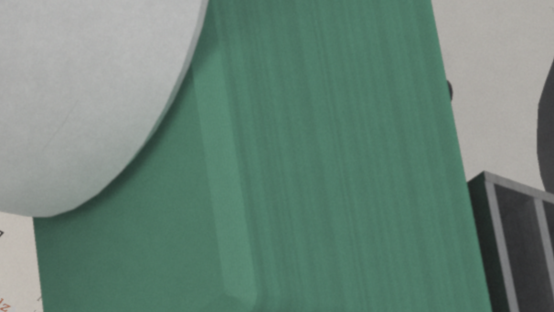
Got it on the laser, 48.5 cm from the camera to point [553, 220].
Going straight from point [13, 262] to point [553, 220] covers 41.6 cm.
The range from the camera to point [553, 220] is 48.5 cm.
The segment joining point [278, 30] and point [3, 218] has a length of 45.8 cm.
